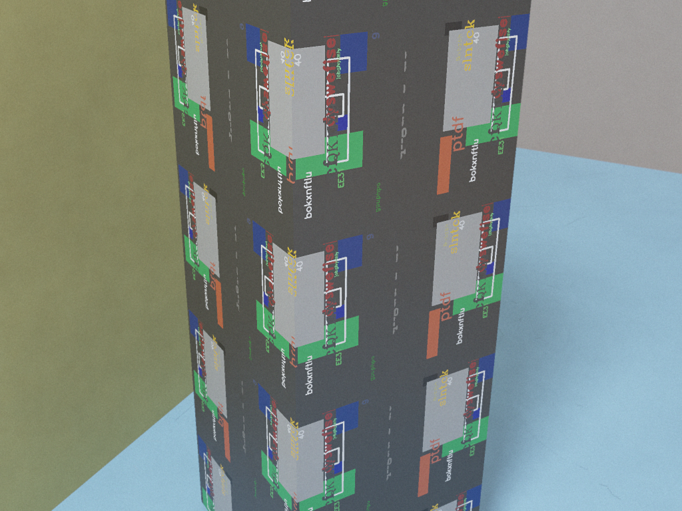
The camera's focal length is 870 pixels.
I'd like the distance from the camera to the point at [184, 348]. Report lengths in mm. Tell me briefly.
I'd estimate 374 mm.
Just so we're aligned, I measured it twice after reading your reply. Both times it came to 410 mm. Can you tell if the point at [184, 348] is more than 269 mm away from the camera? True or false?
True.
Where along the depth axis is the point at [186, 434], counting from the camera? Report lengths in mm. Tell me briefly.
The depth is 395 mm.
